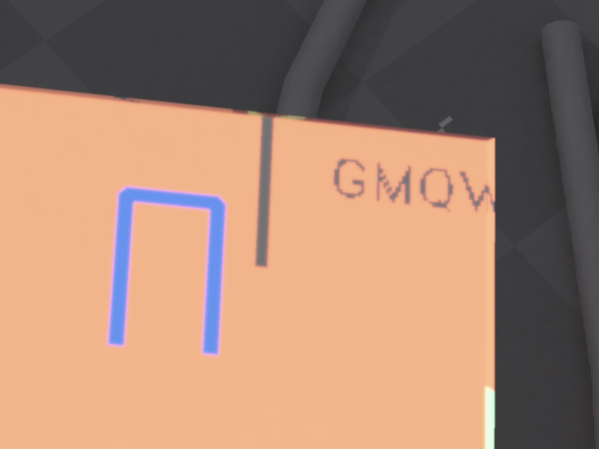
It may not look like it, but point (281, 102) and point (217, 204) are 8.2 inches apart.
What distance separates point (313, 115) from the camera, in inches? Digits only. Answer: 16.7
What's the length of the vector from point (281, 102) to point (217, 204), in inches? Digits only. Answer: 8.2
